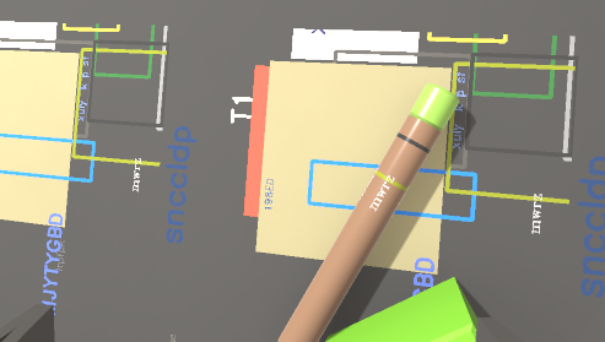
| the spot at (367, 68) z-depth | 19.3 cm |
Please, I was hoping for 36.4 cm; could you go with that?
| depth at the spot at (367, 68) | 19.3 cm |
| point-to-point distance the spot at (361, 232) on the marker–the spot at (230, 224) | 5.5 cm |
